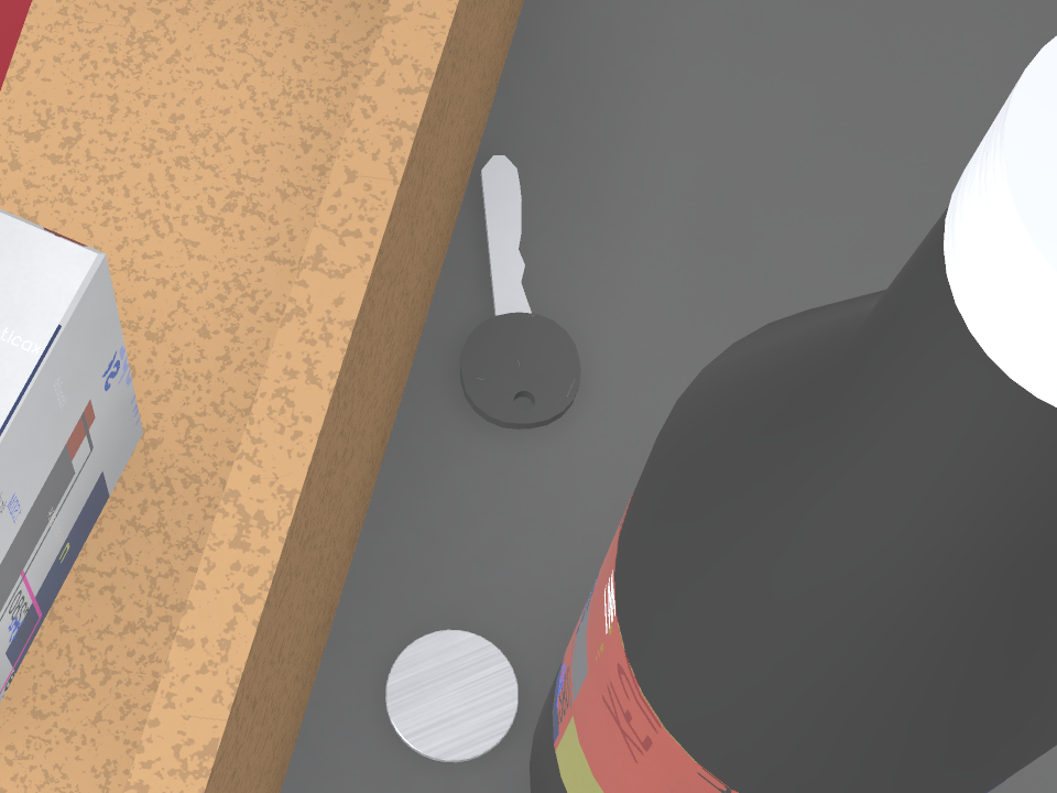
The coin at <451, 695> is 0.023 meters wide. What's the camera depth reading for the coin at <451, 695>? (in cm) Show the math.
Actual span ≈ 2.3 cm, as given
Edges: (385, 696), (518, 696)
Span in pixels = 518 − 385 = 133 px
Focal length ≈ 2160 px
Depth = focal length × actual span / span in pixels = 2160 × 2.3 / 133 = 37.4 cm
